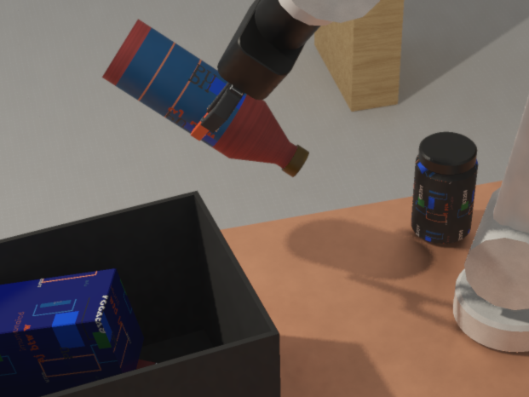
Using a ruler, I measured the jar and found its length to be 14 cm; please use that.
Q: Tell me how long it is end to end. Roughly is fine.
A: 14 cm
